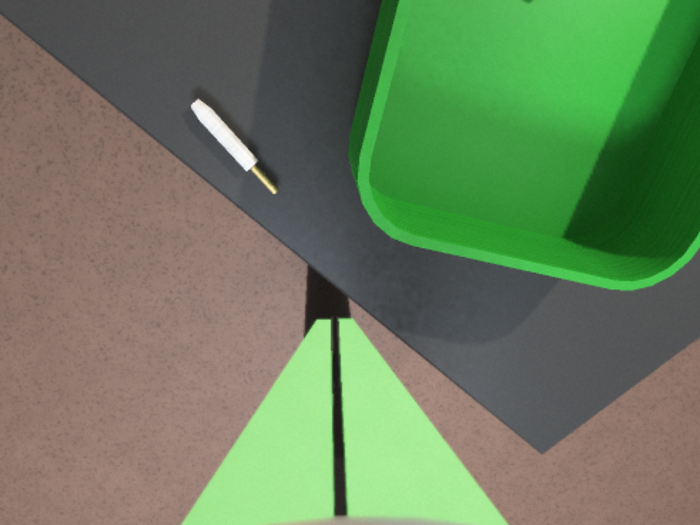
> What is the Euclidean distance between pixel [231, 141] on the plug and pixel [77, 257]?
103 cm.
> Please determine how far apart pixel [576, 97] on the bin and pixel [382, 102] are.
12 cm.
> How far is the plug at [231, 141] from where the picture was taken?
24 cm.
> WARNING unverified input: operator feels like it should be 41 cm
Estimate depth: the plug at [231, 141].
24 cm.
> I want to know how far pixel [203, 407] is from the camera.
128 cm.
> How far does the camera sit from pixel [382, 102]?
18 cm.
